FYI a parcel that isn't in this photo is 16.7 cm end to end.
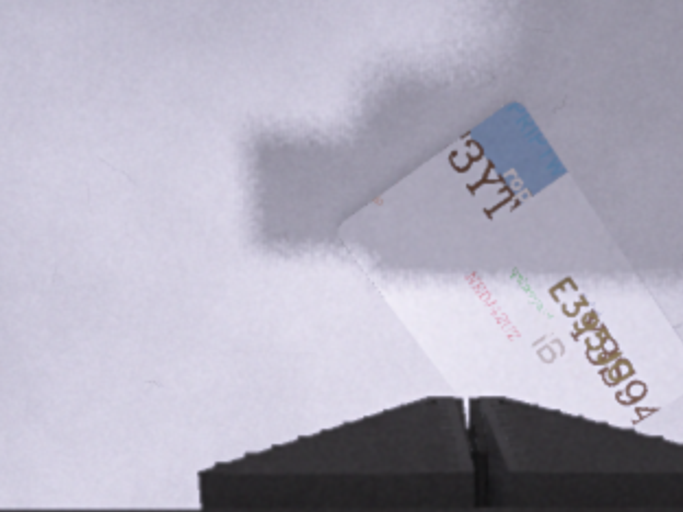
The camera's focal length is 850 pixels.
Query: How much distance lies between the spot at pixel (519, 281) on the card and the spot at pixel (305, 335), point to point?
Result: 5.6 cm
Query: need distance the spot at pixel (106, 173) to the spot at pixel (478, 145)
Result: 8.9 cm
